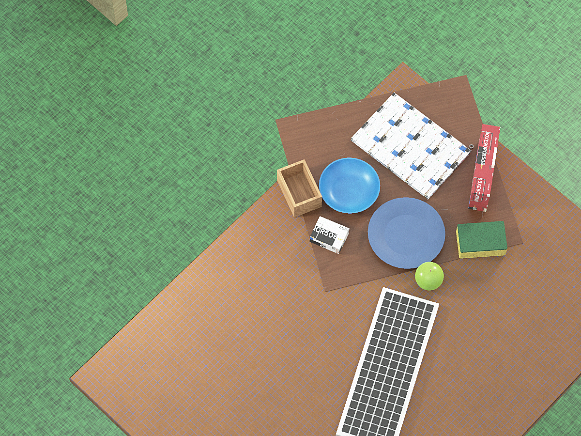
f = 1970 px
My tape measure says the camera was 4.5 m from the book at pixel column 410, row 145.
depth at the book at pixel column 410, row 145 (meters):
4.5
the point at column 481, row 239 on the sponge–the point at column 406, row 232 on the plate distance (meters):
0.17
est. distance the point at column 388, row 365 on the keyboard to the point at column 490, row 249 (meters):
0.35
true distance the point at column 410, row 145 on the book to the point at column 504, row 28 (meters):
1.29
